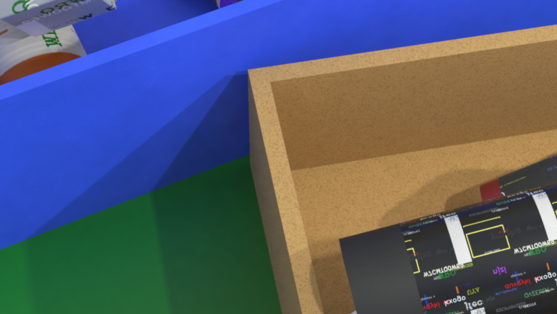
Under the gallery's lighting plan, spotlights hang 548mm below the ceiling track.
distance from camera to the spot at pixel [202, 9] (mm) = 1175
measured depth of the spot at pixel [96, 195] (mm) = 1048
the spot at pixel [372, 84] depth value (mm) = 1011
